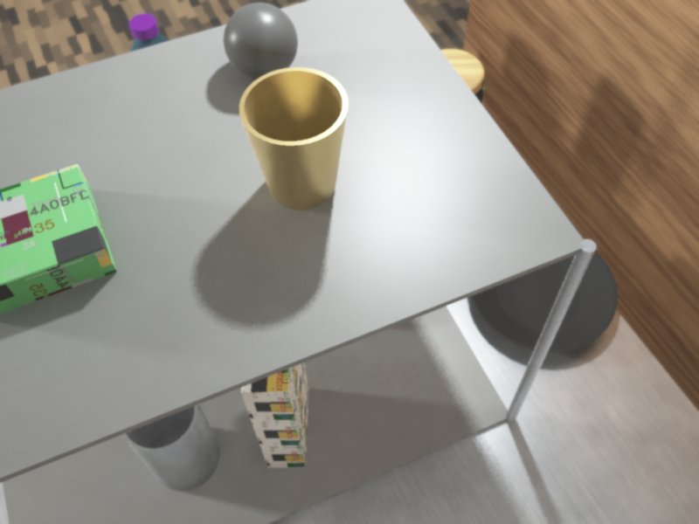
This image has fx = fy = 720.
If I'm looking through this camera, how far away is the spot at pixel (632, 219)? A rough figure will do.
Roughly 94 cm
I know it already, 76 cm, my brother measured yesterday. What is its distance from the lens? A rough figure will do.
76 cm
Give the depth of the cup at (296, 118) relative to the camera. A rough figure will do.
Roughly 40 cm
